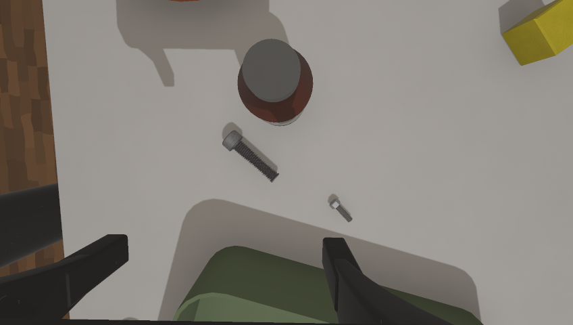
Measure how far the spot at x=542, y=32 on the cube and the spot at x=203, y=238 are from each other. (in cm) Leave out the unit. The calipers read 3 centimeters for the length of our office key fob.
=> 35
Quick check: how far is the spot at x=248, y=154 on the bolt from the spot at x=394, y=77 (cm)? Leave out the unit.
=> 15.7
